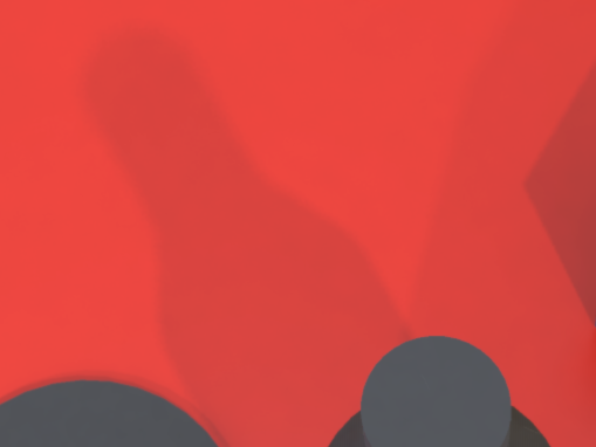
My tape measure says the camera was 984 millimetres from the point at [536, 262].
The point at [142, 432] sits 966 millimetres from the camera.
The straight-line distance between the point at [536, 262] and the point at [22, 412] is 204 millimetres.
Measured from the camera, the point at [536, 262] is 984 millimetres away.
